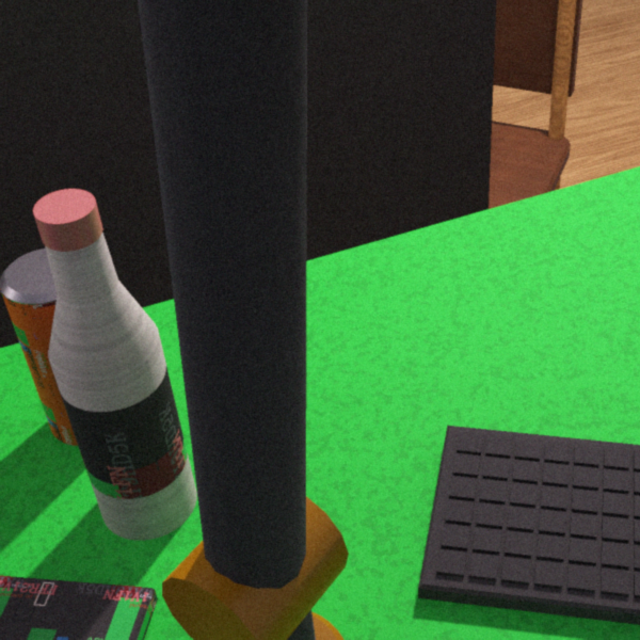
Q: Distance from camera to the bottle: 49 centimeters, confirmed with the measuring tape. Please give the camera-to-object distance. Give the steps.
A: Distance from the camera: about 49.0 cm (as stated)
There's nothing to calculate: the depth is 49.0 cm.
